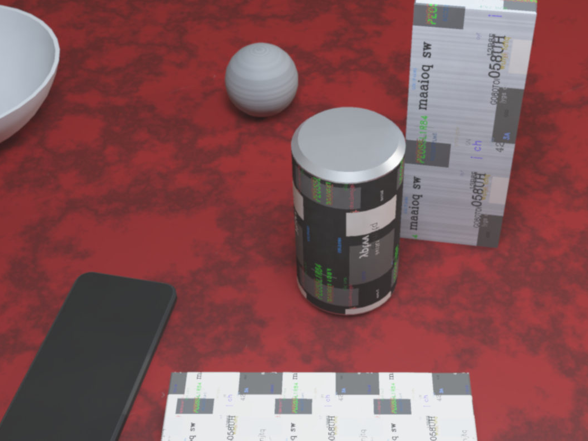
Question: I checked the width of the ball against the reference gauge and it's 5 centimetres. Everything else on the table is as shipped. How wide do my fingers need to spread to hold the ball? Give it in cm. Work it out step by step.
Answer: Real size = 5.0 cm, as given
So the width is 5.0 cm.
